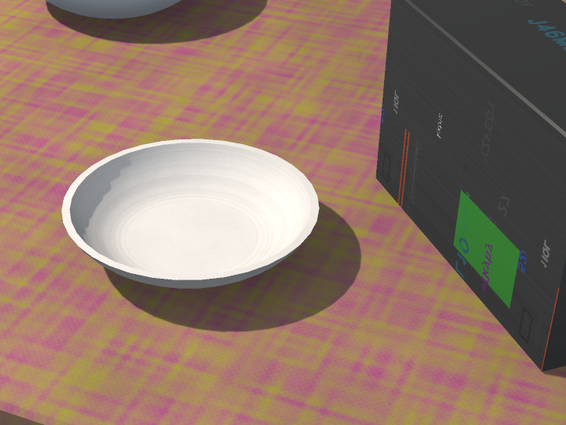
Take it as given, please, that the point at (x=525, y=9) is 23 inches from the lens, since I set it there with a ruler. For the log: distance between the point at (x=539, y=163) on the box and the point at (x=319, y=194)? 7 inches
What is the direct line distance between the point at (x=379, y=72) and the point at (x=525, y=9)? 8.2 inches
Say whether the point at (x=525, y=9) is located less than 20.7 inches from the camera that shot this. Nope
